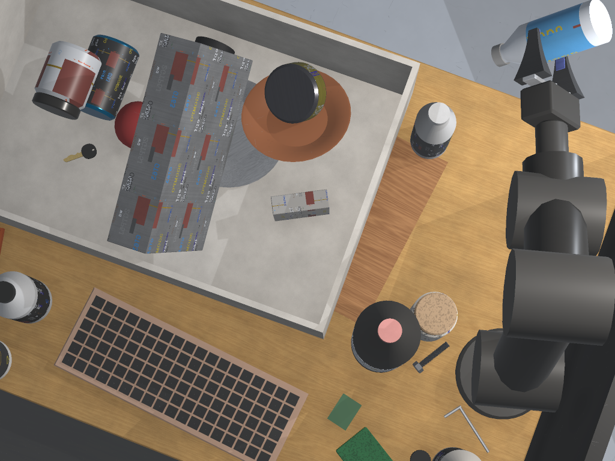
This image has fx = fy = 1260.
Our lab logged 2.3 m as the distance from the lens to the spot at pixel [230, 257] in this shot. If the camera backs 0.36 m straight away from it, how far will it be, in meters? That comes to 2.66 m.
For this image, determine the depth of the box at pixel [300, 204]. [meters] Along the camera's viewing axis, the box at pixel [300, 204] is 2.23 m out.
